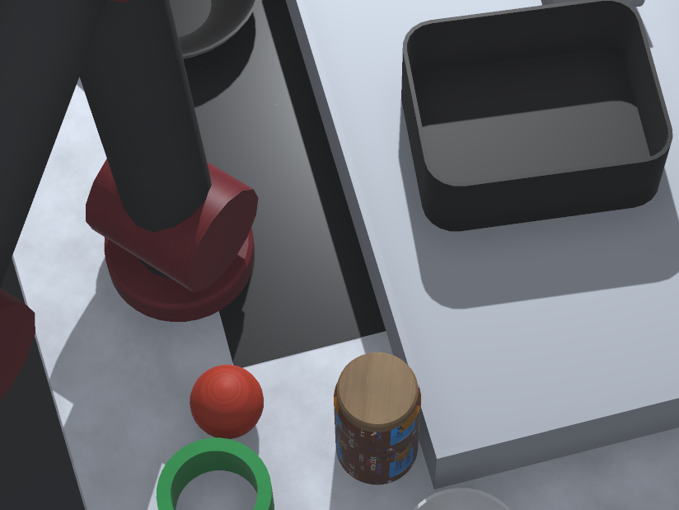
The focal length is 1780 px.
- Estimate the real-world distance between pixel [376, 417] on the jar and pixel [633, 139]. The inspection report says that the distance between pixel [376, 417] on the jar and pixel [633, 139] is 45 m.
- 45 m can't be right. It looks like about 45 cm.
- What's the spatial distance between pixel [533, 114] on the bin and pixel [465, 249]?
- 16.6 cm
